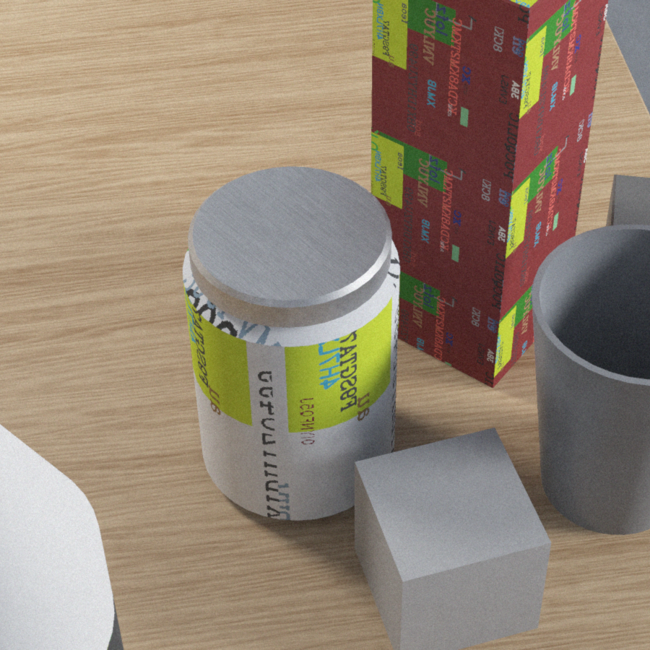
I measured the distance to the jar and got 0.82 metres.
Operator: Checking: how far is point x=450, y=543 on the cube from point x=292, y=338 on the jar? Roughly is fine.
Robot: about 0.14 metres
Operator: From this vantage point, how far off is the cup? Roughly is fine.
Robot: about 0.93 metres
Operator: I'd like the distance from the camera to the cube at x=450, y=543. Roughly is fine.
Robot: about 0.83 metres
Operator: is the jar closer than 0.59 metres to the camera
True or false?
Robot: false
